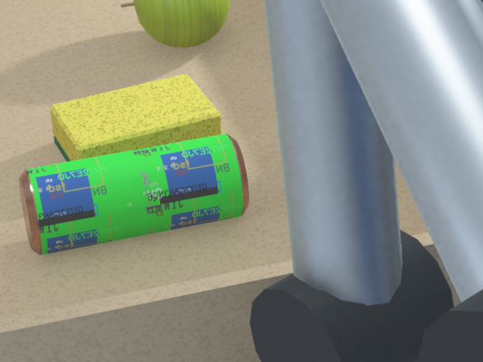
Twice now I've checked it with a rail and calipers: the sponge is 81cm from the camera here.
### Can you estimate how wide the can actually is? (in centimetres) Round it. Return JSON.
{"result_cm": 4}

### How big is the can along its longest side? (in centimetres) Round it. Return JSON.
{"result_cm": 10}

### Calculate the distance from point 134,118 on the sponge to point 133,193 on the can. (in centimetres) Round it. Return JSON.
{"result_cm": 8}

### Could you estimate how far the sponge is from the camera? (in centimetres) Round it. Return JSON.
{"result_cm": 81}

